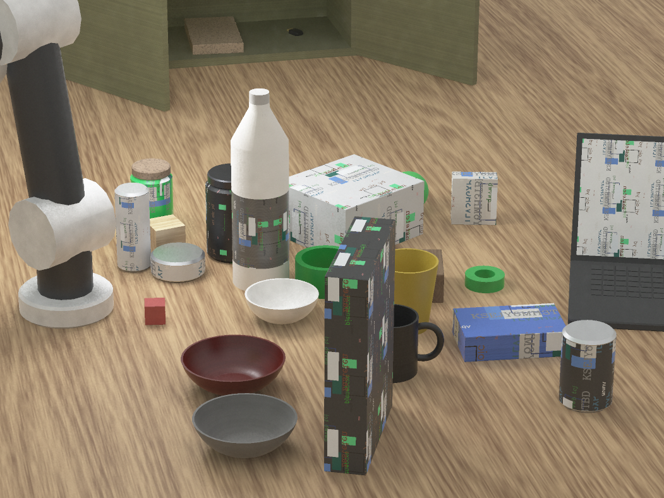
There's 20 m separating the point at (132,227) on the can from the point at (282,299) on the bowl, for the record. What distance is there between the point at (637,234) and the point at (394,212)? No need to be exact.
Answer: Approx. 0.4 m.
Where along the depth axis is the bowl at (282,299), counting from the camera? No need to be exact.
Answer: Approx. 3.3 m.
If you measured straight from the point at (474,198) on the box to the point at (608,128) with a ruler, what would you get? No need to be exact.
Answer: Approx. 0.5 m.
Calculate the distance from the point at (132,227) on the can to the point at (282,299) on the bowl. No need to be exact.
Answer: About 0.3 m, going by the photo. Is 20 m a typo?
